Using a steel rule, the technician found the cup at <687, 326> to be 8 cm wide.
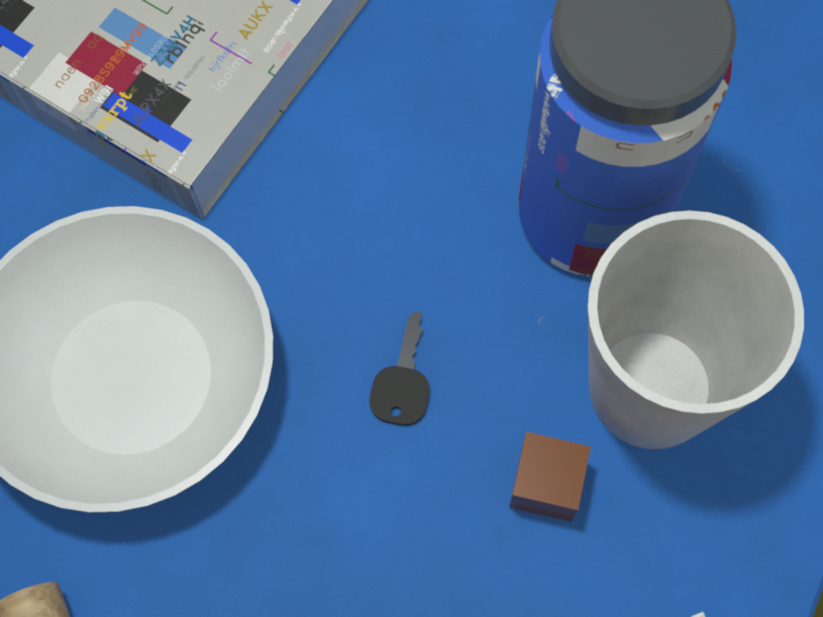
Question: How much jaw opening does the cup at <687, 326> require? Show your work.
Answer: Physical size = 8.0 cm (given)
Answer: 8.0 cm
